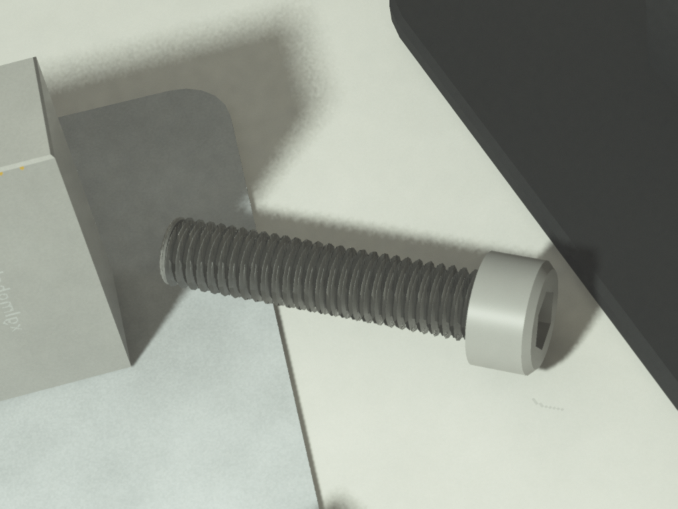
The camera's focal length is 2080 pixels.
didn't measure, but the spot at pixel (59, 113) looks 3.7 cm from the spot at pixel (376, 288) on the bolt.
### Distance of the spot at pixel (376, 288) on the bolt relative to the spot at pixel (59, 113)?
~14.2 cm

